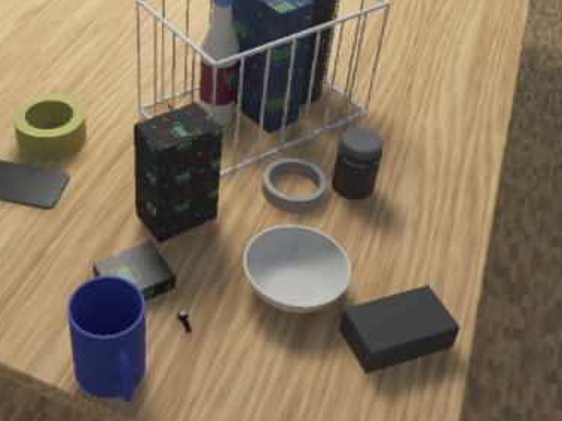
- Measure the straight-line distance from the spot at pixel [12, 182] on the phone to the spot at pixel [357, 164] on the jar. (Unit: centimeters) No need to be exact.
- 50 cm
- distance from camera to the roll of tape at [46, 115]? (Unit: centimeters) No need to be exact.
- 124 cm
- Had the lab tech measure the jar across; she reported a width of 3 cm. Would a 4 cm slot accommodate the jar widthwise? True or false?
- true
